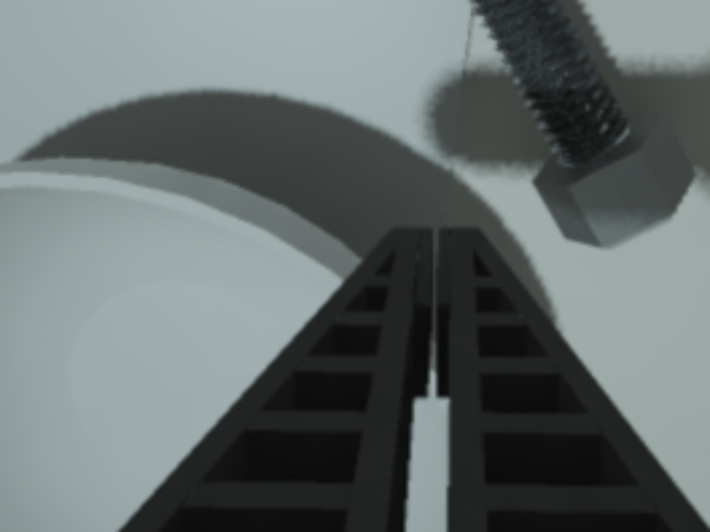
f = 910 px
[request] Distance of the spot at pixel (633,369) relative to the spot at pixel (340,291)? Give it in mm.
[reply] 161 millimeters
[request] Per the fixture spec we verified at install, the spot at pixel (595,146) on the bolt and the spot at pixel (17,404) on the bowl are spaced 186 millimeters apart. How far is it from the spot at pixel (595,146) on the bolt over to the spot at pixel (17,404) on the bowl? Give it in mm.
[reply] 186 millimeters
